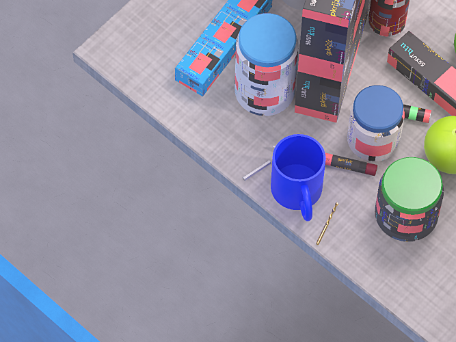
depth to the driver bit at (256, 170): 2.8 meters.
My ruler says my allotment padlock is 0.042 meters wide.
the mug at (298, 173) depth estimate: 2.8 meters.
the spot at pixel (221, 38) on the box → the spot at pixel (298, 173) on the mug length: 0.2 meters.
